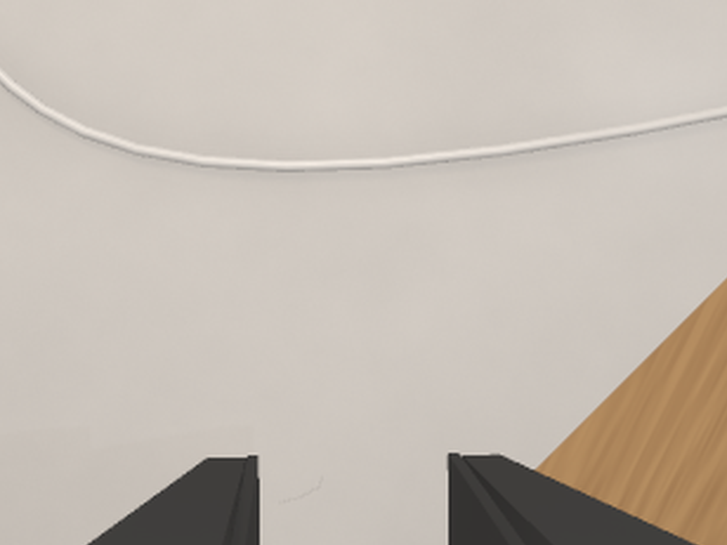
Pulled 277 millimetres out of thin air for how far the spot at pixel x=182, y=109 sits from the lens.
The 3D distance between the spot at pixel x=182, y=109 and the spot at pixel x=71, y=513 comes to 116 millimetres.
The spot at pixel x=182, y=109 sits 202 millimetres from the camera.
